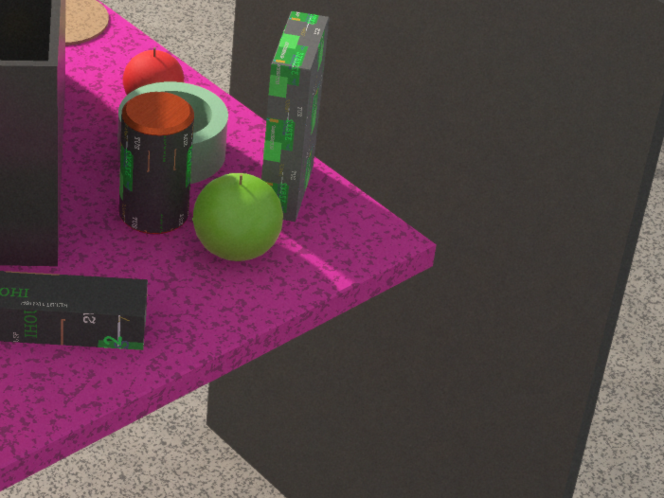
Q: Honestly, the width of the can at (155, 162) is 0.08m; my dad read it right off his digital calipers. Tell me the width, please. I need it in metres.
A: 0.08m
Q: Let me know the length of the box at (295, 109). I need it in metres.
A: 0.23m
